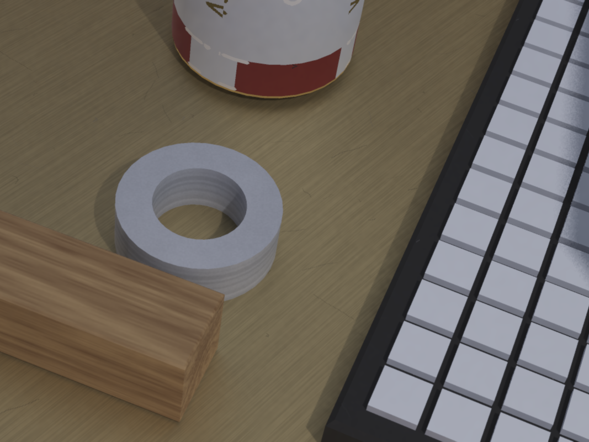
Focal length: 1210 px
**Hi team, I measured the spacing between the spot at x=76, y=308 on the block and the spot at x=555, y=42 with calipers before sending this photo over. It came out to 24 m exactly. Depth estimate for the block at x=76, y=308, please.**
Approximately 35.9 centimeters.

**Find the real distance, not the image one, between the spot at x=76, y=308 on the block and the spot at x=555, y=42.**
About 23.6 centimeters, going by the photo. Is 24 m a typo?

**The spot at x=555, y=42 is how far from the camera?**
Approximately 49 centimeters.

